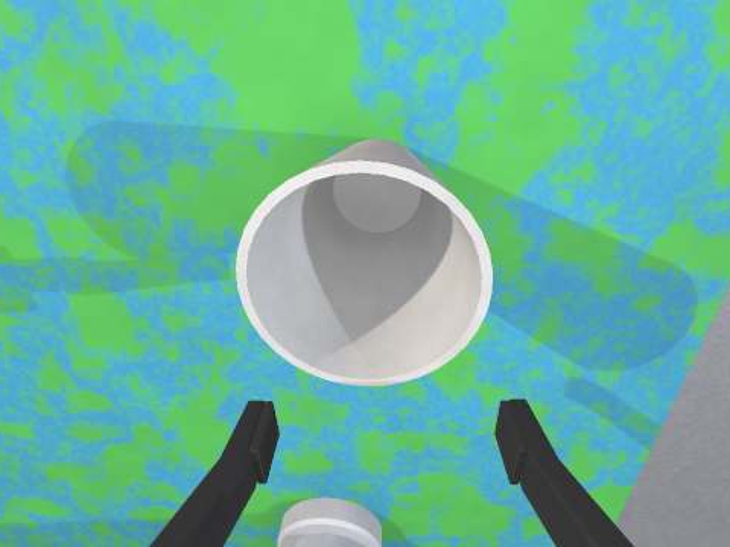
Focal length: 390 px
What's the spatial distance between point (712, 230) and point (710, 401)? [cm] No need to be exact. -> 164 cm
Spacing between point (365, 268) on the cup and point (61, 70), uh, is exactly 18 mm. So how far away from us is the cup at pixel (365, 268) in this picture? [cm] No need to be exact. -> 19 cm
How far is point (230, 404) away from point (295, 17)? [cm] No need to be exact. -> 25 cm
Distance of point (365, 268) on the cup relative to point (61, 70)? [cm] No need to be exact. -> About 18 cm, going by the photo. Is 18 mm a typo?
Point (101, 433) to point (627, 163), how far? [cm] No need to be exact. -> 40 cm
